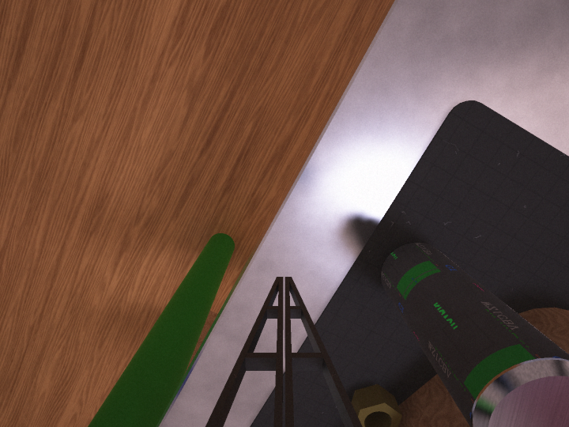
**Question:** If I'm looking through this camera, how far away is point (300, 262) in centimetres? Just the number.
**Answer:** 25.2

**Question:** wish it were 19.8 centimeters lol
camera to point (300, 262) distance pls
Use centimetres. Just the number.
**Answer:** 25.2

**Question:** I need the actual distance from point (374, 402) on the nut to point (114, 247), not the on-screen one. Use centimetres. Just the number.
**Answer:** 101.2

